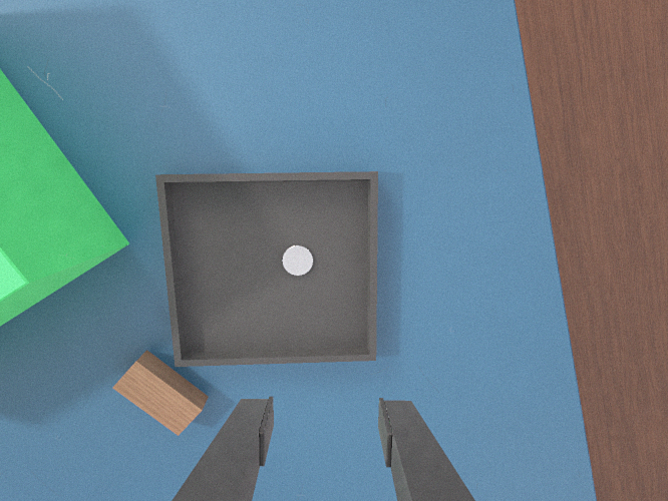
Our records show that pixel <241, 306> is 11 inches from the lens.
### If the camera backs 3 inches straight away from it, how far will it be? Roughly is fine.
Going by the figure you gave, it's 14 inches.

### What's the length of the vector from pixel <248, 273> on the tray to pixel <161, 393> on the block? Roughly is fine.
4 inches

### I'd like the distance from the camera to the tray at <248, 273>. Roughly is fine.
11 inches.

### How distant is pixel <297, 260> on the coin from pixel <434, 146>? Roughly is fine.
It comes to 5 inches.

